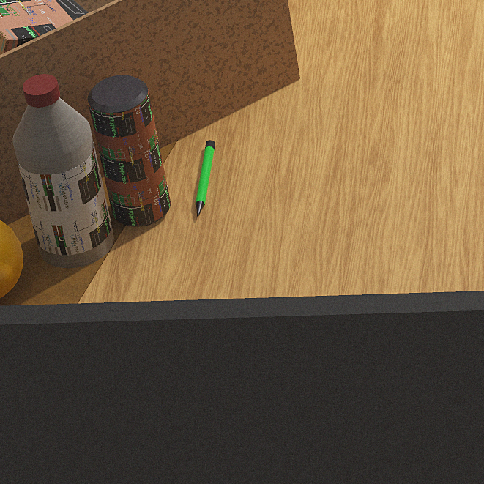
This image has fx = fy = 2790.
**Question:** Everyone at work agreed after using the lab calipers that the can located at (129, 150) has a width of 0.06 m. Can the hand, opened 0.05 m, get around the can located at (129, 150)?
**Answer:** no

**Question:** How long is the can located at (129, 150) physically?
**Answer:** approximately 0.16 m

